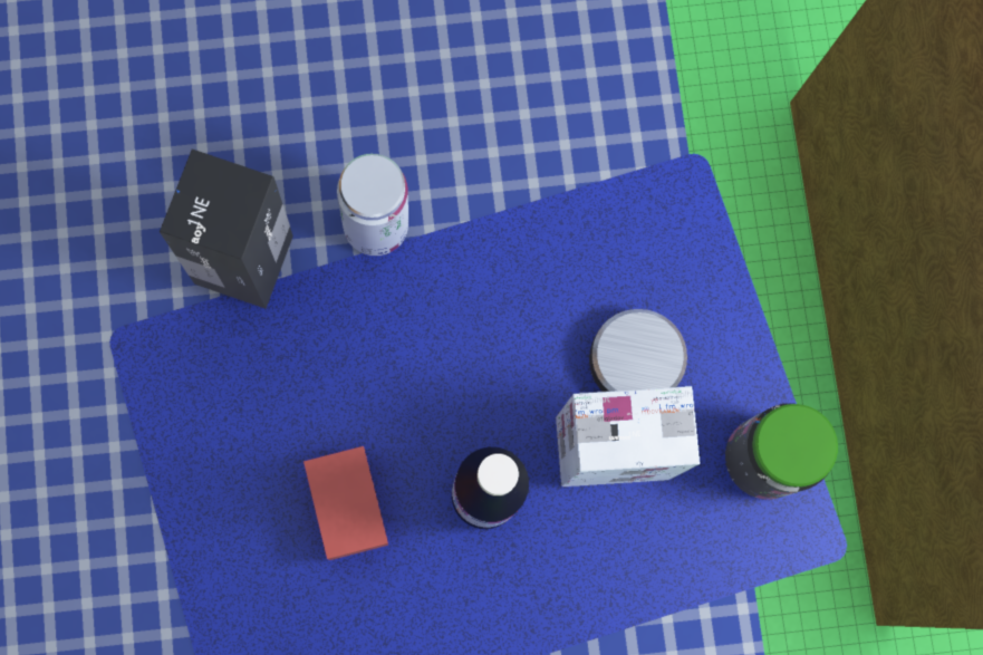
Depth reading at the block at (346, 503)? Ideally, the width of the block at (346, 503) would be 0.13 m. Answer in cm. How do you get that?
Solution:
True span: about 5.2 cm
Edges: (316, 510), (375, 496)
Apparent span = sqrt((375 - 316)^2 + (510 - 496)^2) = 61 px
Focal length: about 1570 px
Distance = focal length * true span / apparent span = 1570 * 5.2 / 61 = 133.8 cm
